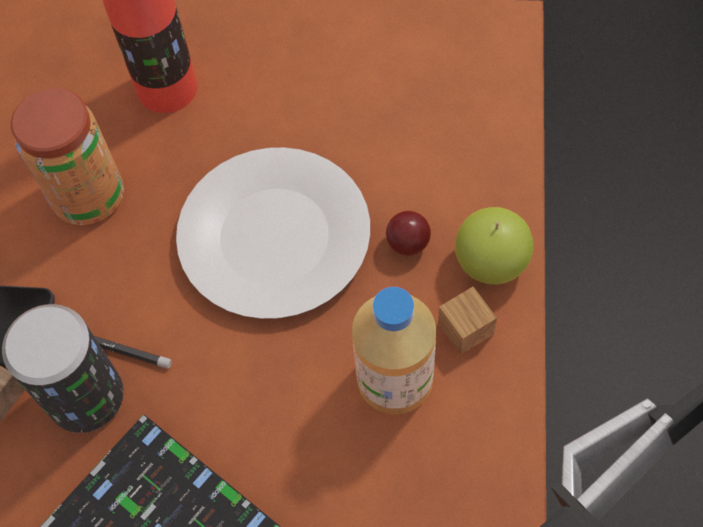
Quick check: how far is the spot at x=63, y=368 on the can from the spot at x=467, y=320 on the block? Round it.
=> I get 0.33 metres.
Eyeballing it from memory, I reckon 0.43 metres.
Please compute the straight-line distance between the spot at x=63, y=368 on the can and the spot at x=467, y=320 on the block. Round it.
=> 0.33 metres
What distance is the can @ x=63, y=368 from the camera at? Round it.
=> Approximately 0.8 metres.
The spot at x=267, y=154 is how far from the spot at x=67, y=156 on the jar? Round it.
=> Around 0.19 metres, point to point.
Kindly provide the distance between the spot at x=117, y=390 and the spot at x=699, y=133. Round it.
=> Close to 1.38 metres.
